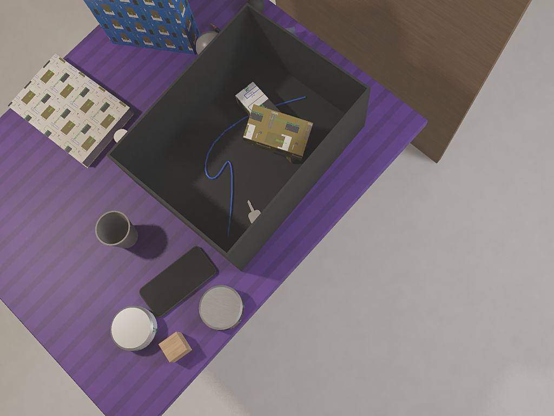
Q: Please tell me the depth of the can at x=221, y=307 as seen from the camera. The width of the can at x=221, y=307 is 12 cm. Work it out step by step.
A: True size = 12.0 cm, as given
Edge pixels: (199, 307), (244, 307)
Size in pixels = 244 - 199 = 45 px
Focal length: about 550 px
Distance from the camera = focal length * true size / size in pixels = 550 * 12.0 / 45 = 146.7 cm
